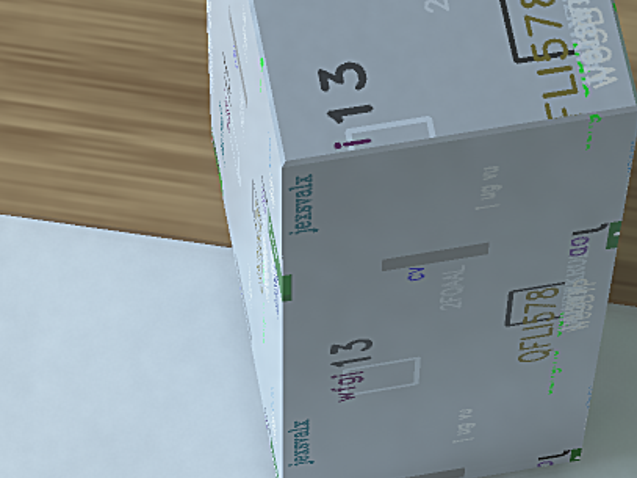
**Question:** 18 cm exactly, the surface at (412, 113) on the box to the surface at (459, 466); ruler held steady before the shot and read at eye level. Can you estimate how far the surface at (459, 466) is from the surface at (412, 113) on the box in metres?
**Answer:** 0.18 m

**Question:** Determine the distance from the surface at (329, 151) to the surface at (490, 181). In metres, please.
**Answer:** approx. 0.041 m

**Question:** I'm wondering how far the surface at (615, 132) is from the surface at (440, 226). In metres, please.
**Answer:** approx. 0.048 m

